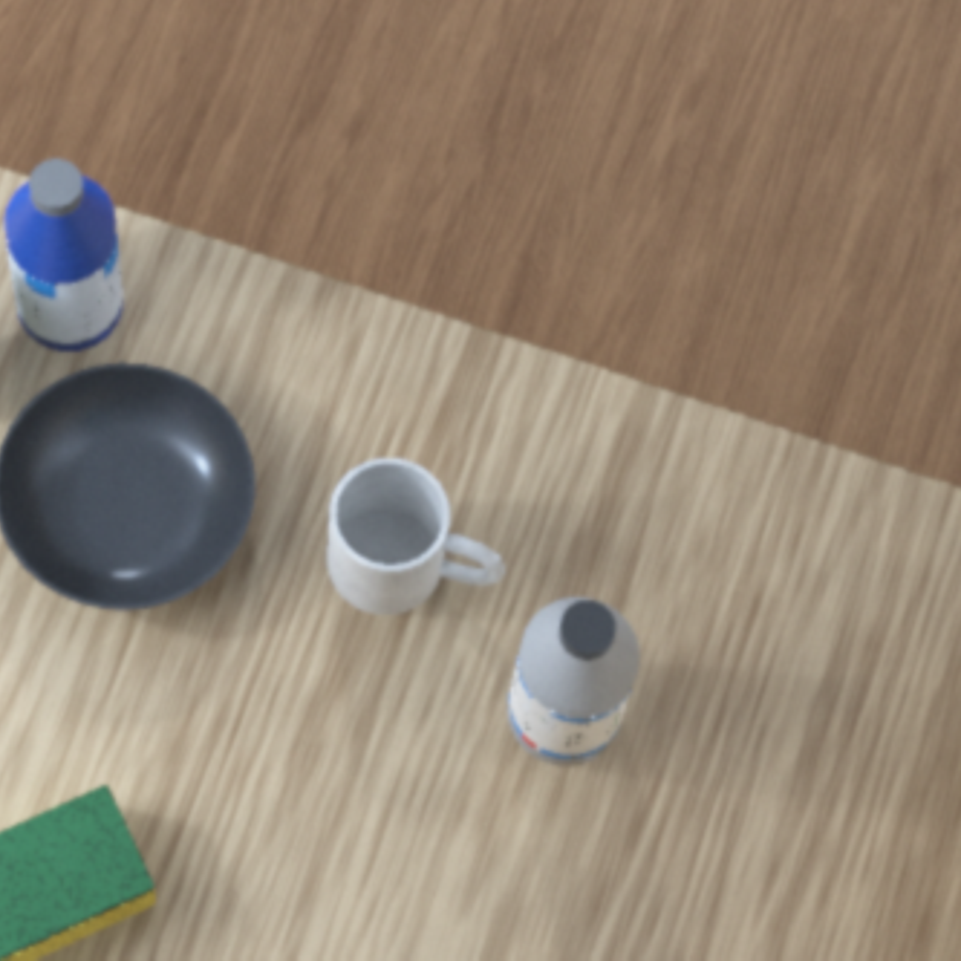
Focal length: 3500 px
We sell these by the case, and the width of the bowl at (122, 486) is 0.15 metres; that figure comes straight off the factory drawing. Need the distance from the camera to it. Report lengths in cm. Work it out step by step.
True size ~ 15.0 cm (given)
Edge pixels: (33, 576), (213, 396)
Size in pixels = sqrt((213 - 33)**2 + (576 - 396)**2) = 255 px
Distance = focal length * true size / size in pixels = 3500 * 15.0 / 255 = 205.9 cm
